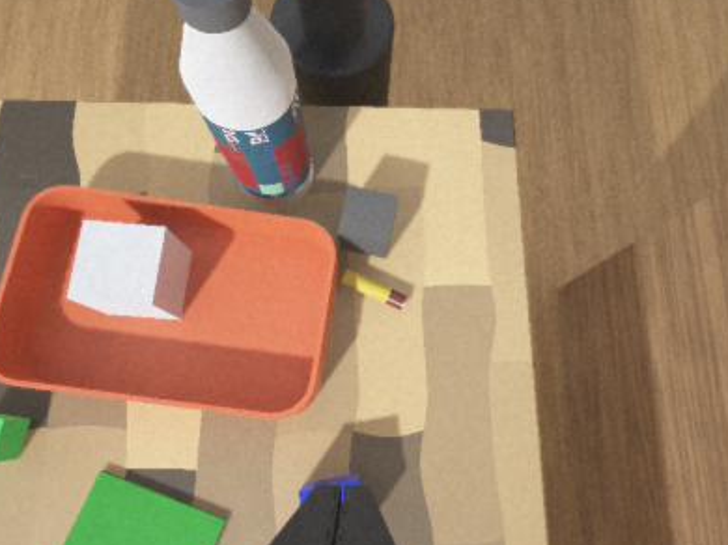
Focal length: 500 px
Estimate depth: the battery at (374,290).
0.326 m
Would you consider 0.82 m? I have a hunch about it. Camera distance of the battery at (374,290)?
0.326 m
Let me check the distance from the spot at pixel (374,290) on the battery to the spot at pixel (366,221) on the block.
0.045 m
